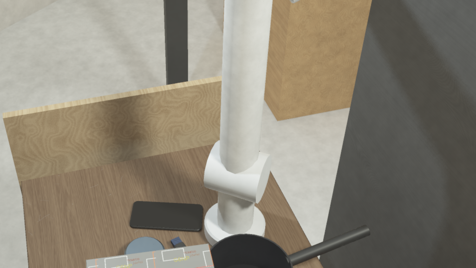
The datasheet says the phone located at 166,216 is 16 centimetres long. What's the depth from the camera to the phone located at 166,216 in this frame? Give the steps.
Actual span = 16.0 cm (as stated)
Opposite edges: (131, 214), (201, 218)
Apparent span = sqrt((201 - 131)^2 + (218 - 214)^2) = 70 px
Focal length ≈ 610 px
Distance from the camera = focal length * actual span / apparent span = 610 * 16.0 / 70 = 139.4 cm
